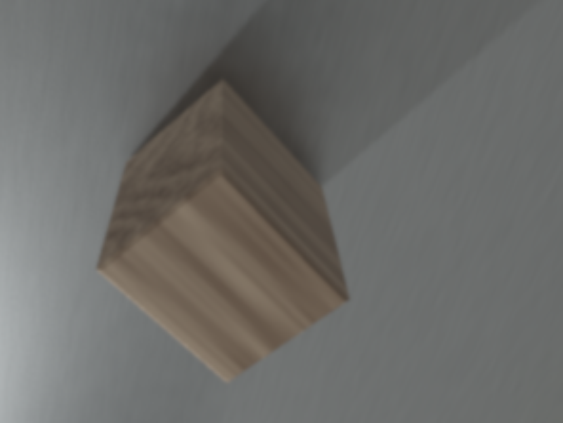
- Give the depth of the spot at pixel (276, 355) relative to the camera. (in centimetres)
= 27.9
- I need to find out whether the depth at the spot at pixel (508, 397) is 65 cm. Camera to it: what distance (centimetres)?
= 29.6
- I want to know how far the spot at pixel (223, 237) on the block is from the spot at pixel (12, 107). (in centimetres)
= 9.3
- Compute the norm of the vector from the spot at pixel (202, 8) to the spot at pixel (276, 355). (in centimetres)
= 13.2
